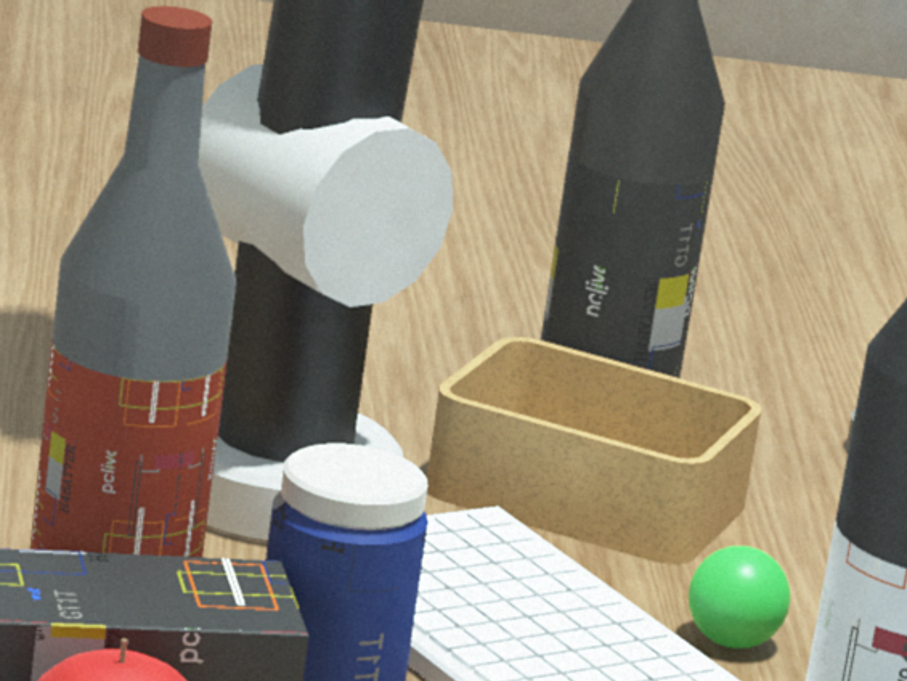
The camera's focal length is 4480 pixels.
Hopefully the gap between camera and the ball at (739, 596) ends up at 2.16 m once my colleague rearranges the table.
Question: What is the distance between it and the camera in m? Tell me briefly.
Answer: Its depth is about 2.11 m.

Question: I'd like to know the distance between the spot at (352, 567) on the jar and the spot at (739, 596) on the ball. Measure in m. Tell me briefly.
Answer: Looks like 0.22 m.

